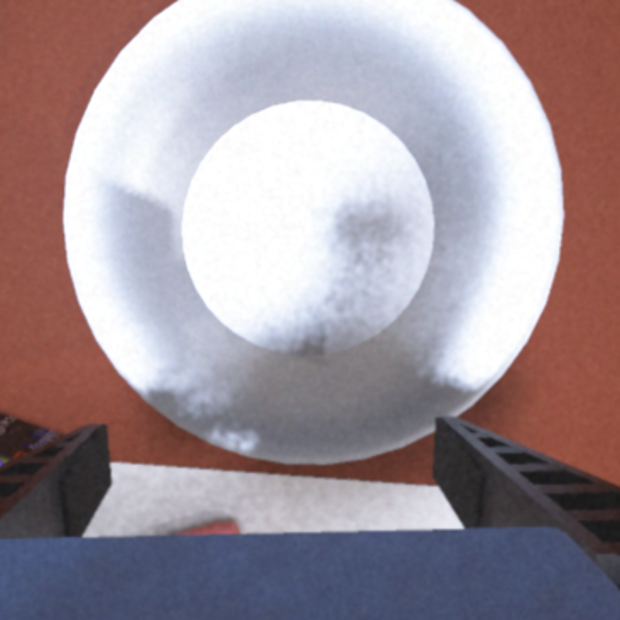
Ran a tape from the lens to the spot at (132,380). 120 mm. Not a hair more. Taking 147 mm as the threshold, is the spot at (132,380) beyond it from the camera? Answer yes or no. no
